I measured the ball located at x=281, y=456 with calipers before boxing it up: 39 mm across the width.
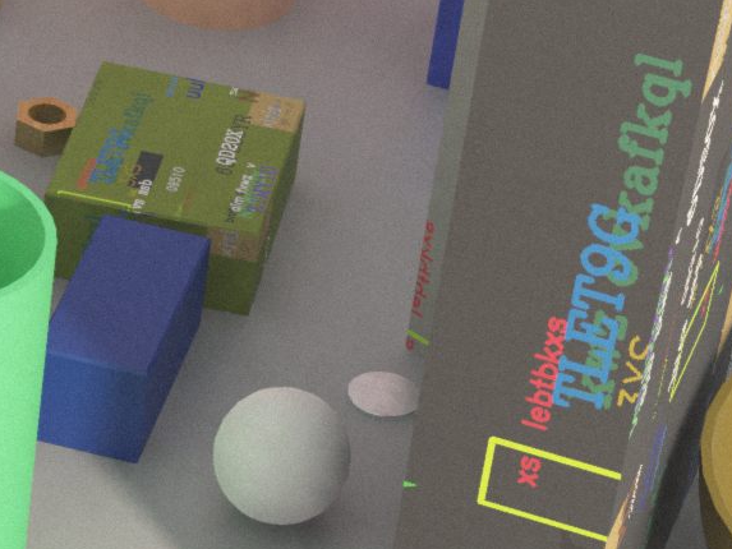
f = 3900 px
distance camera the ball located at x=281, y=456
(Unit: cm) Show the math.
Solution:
True span: about 3.9 cm (your figure)
Edges: (233, 407), (330, 504)
Span in the image = sqrt((330 - 233)^2 + (504 - 407)^2) = 137 px
Distance = focal length * true span / span in the image = 3900 * 3.9 / 137 = 111.0 cm
